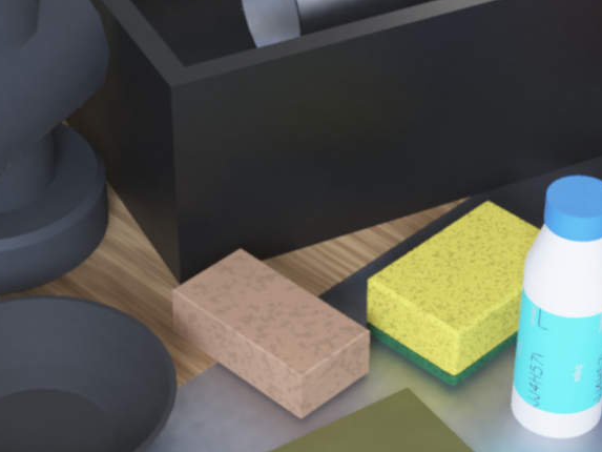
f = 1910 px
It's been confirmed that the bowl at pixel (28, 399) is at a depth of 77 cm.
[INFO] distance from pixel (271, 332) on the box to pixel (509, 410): 10.1 cm
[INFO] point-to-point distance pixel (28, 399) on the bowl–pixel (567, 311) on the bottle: 22 cm
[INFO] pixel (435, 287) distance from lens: 78.6 cm
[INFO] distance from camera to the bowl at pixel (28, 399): 77 cm
